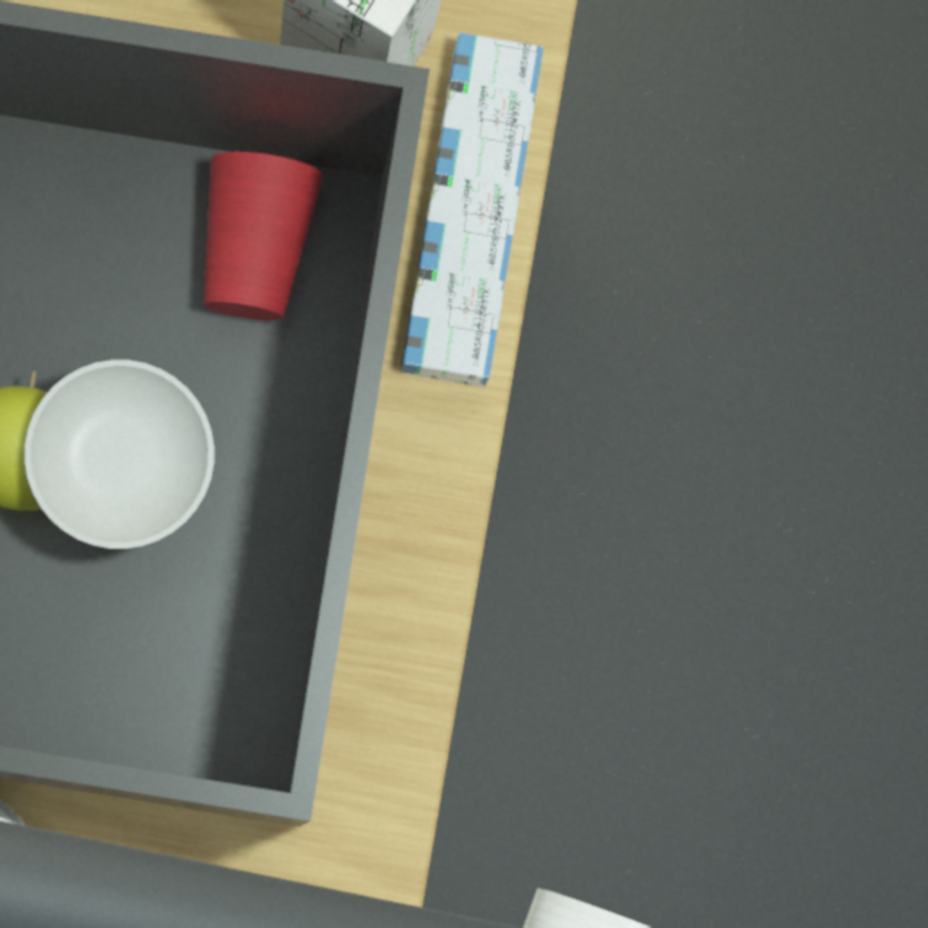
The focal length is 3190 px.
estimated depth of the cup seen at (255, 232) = 1.8 m
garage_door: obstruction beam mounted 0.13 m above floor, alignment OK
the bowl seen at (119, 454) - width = 0.1 m
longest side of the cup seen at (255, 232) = 0.1 m
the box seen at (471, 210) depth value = 1.9 m
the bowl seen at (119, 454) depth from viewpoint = 1.8 m
